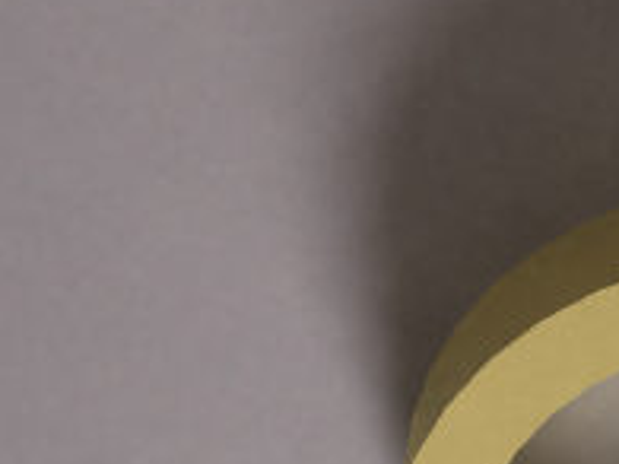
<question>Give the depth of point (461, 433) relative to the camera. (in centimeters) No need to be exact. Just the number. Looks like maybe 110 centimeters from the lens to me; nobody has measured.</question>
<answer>16</answer>
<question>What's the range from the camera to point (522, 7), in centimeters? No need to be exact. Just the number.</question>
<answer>16</answer>
